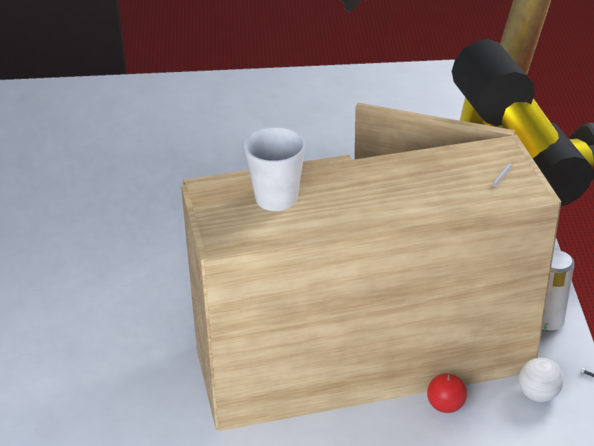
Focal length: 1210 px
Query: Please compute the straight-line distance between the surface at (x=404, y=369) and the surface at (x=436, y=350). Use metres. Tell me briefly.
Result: roughly 0.06 m
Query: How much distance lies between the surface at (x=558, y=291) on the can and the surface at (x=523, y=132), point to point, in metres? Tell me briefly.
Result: Somewhere around 0.25 m.
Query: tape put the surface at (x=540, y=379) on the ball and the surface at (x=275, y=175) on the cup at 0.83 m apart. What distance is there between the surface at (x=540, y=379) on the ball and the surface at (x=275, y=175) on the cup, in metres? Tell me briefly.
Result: 0.83 m
